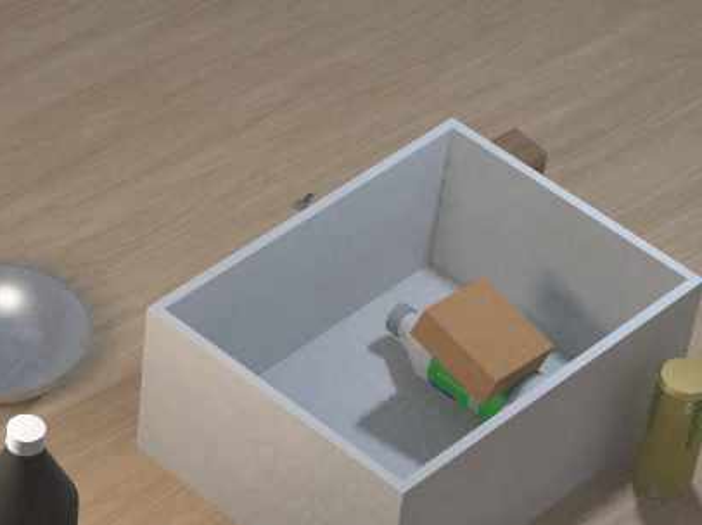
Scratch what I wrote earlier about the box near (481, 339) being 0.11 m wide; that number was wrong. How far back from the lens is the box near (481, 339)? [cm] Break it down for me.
Actual size ≈ 9.7 cm
Opposite edges: (443, 301), (520, 377)
Size in pixels = √((520 - 443)² + (377 - 301)²) = 108 px
Focal length ≈ 3250 px
Distance = focal length × actual size / size in pixels = 3250 × 9.7 / 108 = 291.9 cm
